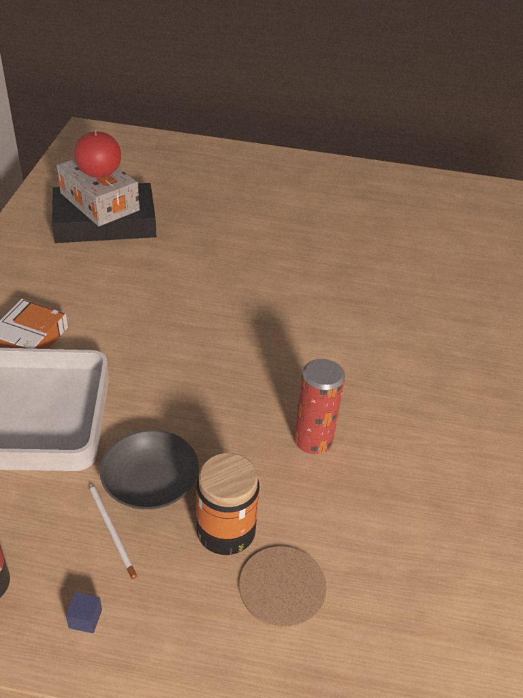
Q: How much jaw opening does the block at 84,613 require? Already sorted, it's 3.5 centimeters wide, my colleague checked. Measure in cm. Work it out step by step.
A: True span = 3.5 cm (as stated)
So the width is 3.5 cm.
